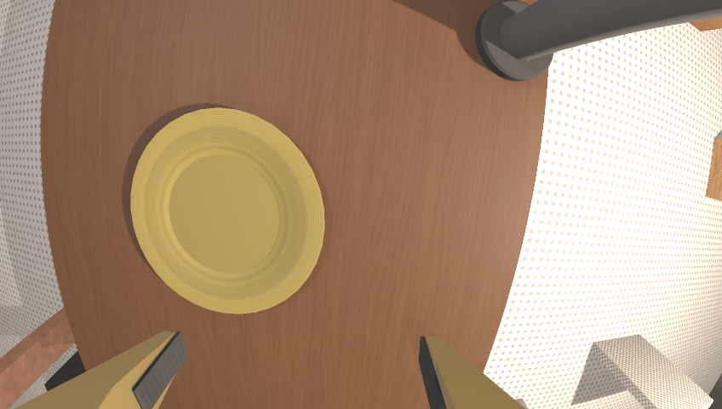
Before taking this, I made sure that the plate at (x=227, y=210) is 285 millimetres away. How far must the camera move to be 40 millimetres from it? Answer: 245 millimetres
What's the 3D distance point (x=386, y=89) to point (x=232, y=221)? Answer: about 179 millimetres
